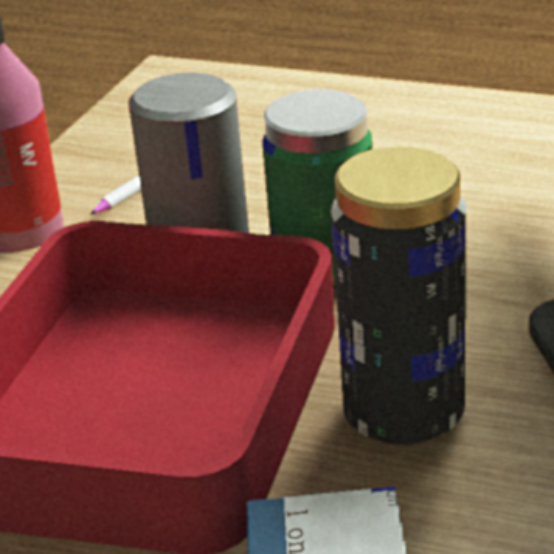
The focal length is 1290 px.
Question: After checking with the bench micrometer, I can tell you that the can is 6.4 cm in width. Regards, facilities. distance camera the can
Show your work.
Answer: Physical size: about 6.4 cm (as stated)
Opposite edges: (136, 160), (241, 149)
Size in the image = sqrt((241 - 136)^2 + (160 - 149)^2) = 106 px
Depth = focal length * physical size / size in the image = 1290 * 6.4 / 106 = 77.9 cm
